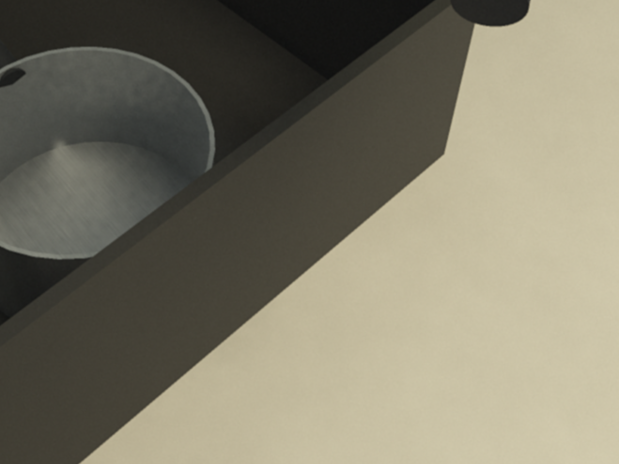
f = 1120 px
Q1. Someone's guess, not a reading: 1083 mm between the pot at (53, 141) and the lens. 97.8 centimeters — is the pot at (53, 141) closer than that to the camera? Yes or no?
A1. Yes

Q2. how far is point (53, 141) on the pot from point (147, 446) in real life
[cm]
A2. 24

